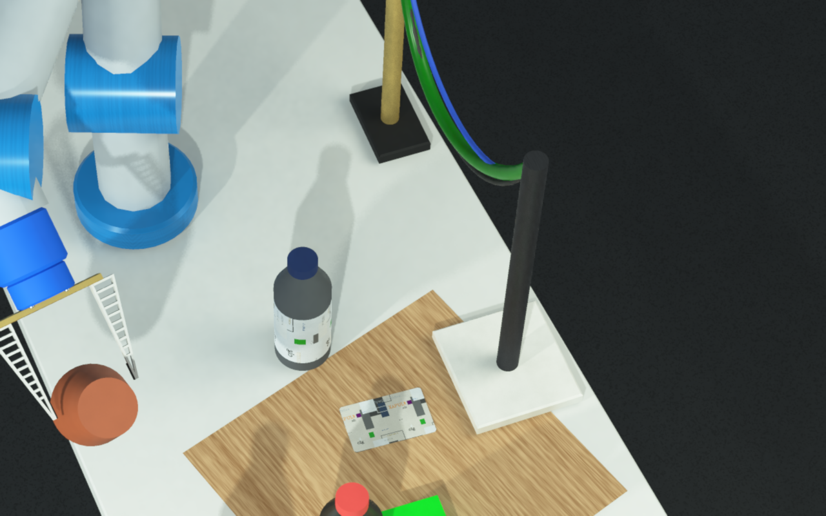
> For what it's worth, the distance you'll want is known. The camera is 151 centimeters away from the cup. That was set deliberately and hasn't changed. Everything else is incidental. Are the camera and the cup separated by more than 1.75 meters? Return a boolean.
False
